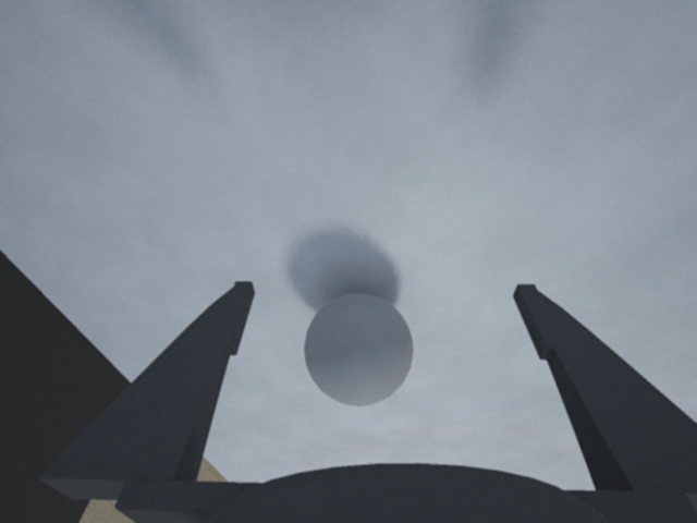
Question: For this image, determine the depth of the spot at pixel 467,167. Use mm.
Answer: 178 mm

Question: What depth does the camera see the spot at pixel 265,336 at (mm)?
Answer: 275 mm

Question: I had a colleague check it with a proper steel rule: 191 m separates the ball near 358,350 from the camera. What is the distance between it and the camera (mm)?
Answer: That 191 m doesn't fit this picture. I'd estimate 191 mm.

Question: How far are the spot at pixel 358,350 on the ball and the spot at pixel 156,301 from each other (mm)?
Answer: 156 mm

